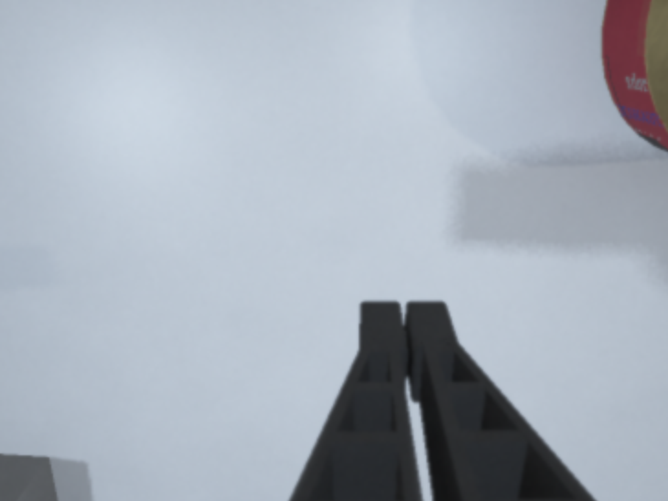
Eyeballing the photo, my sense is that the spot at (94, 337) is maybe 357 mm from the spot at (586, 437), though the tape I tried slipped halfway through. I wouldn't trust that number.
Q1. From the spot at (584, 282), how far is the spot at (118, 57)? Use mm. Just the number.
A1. 176

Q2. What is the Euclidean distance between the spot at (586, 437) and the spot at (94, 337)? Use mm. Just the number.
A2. 210

